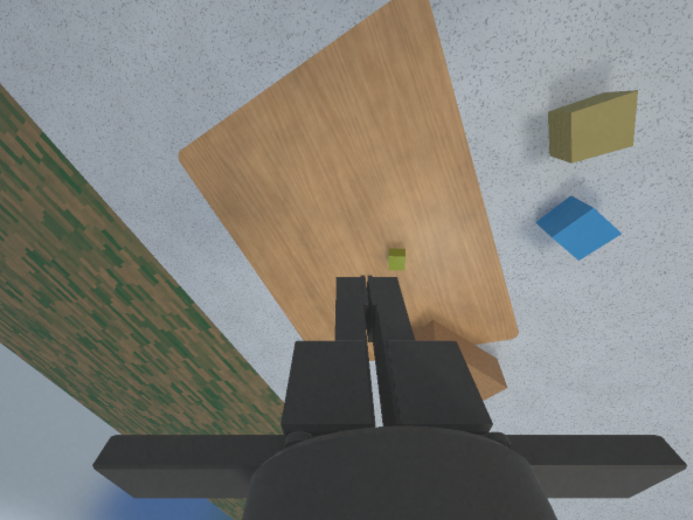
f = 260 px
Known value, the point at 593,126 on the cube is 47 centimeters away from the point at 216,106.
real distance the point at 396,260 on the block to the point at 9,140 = 233.8 centimeters.
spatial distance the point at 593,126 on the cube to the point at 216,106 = 47 centimeters.
